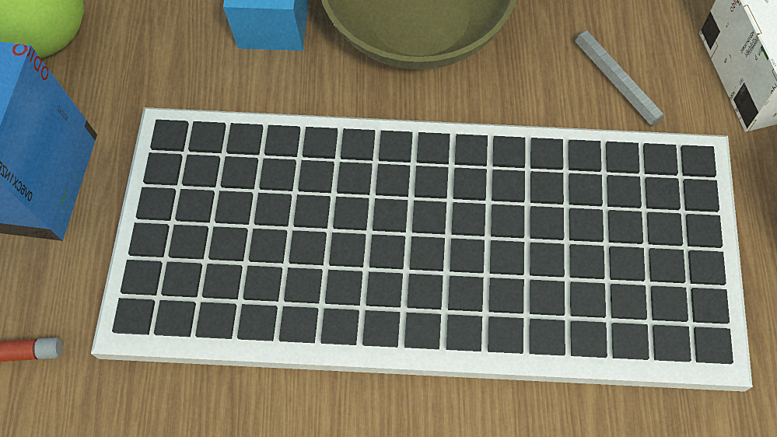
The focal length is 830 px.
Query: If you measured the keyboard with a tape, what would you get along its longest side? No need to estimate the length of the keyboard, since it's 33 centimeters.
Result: 33 centimeters end to end.
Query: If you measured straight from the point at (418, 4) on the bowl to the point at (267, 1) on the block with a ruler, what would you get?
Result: It comes to 10 centimeters.
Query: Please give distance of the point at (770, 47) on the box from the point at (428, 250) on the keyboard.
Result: Straight line: 21 centimeters.
